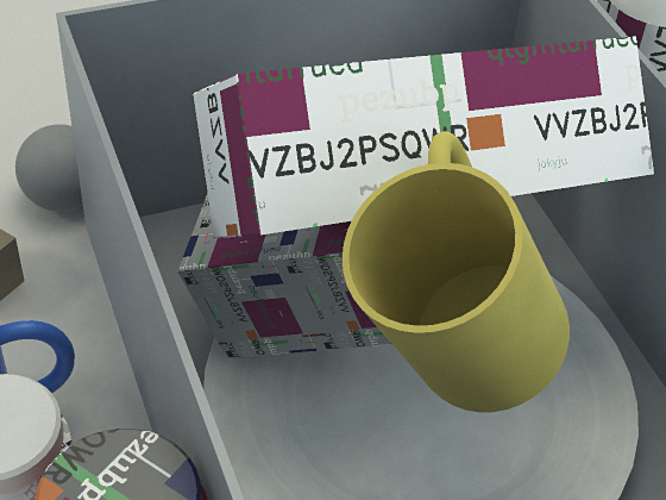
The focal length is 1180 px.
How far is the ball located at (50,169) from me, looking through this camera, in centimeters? 74.4 centimetres.
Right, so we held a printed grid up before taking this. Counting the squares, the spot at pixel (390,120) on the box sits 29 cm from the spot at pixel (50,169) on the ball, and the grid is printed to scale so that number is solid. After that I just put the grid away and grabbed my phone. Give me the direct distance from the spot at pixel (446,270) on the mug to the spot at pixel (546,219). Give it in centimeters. 25.4 centimetres.
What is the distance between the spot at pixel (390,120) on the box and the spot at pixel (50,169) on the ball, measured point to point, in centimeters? 29 centimetres.
